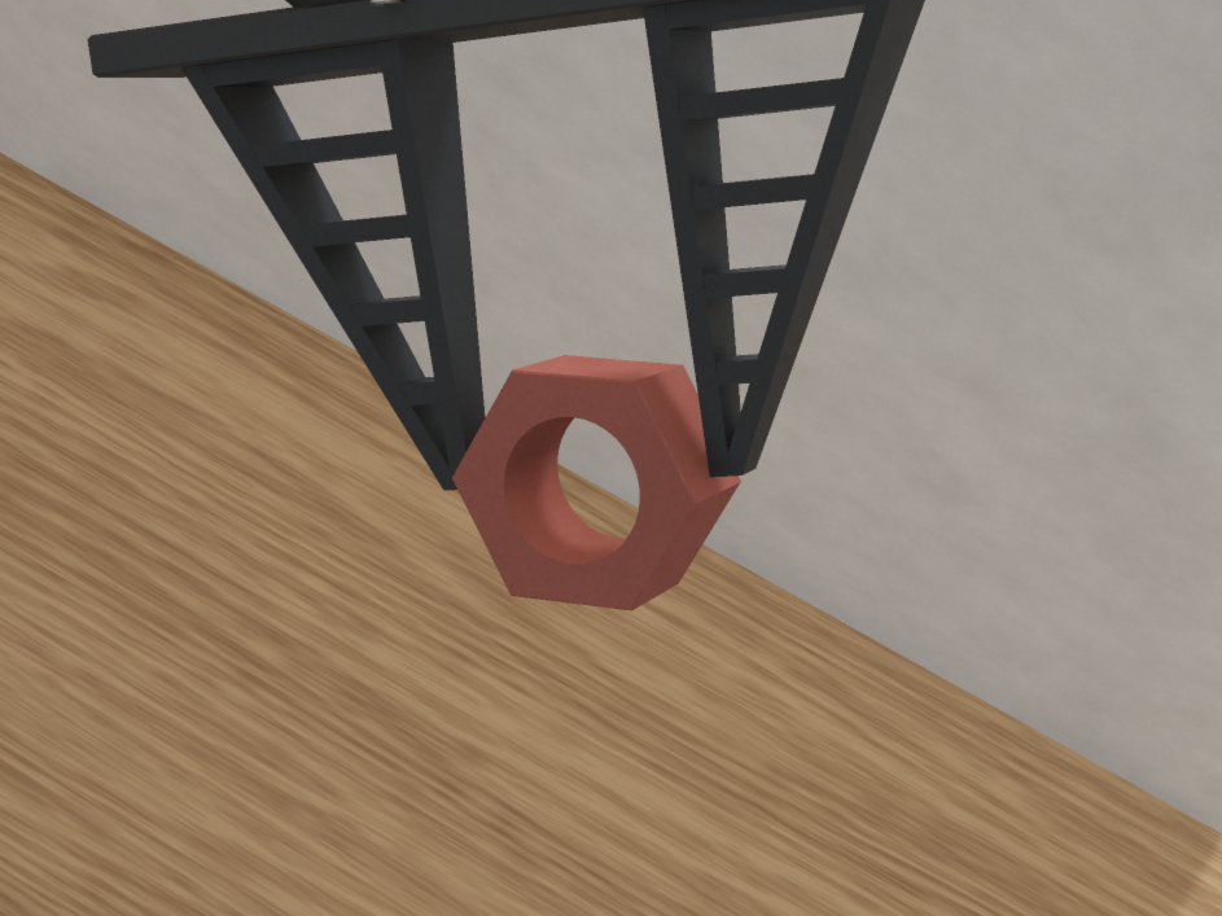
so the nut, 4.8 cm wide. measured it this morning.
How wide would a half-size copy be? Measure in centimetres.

2.4 cm

